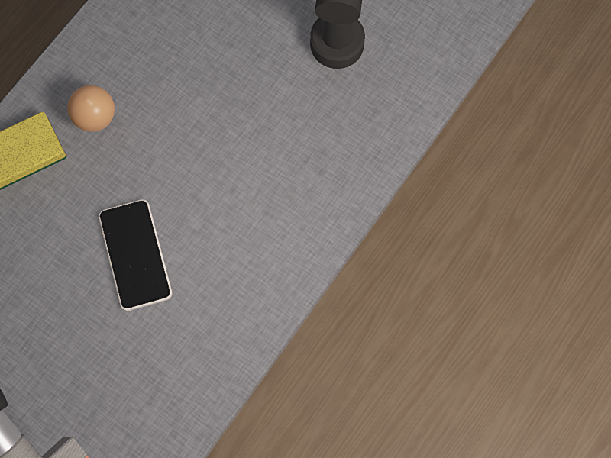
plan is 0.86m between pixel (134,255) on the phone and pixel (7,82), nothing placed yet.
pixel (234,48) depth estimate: 1.55m.
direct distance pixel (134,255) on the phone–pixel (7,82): 1.18m.
